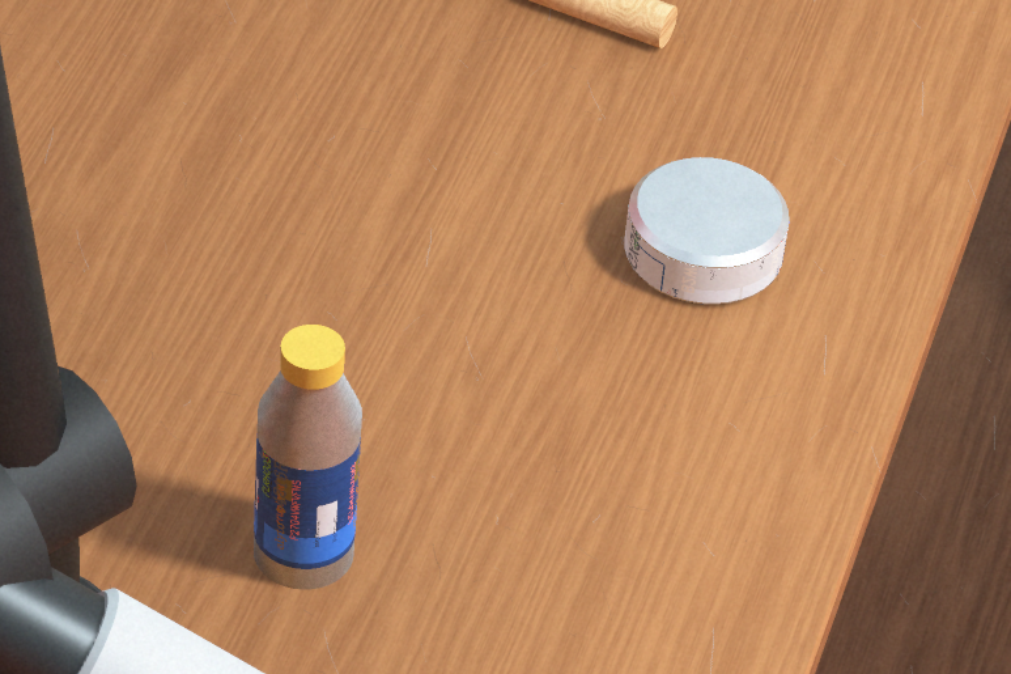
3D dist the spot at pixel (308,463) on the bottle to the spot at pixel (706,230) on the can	0.31 metres.
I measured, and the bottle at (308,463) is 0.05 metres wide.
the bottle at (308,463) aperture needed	0.05 metres.
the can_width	0.09 metres.
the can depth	2.08 metres.
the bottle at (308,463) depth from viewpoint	1.87 metres.
